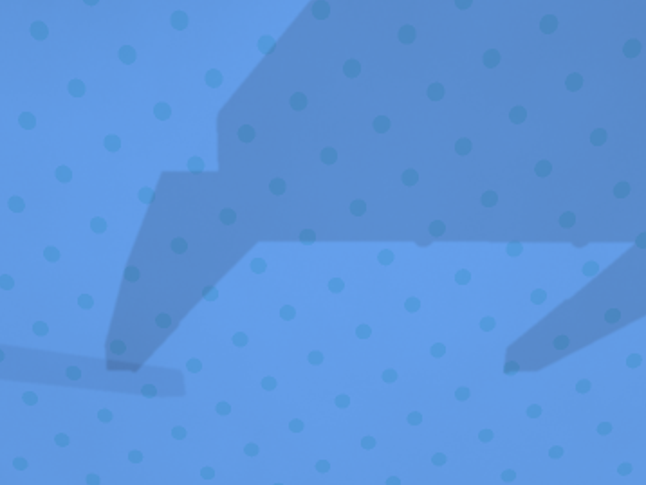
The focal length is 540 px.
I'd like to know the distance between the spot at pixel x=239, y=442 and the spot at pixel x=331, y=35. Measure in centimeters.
9.9 cm

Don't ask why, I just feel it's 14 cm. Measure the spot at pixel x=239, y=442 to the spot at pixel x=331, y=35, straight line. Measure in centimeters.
9.9 cm

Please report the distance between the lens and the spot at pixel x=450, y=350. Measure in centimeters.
13.1 cm

